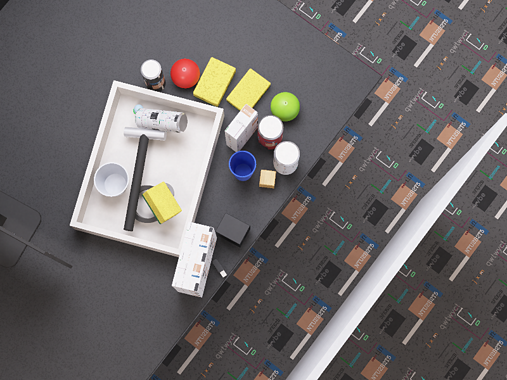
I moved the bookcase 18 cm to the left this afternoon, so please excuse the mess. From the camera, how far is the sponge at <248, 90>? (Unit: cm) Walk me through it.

Real size ≈ 11.0 cm
Edge pixels: (236, 108), (261, 76)
Size in the image = √((261 − 236)² + (108 − 76)²) = 41 px
Focal length ≈ 1000 px
Distance from the camera = focal length × real size / size in the image = 1000 × 11.0 / 41 = 268.3 cm
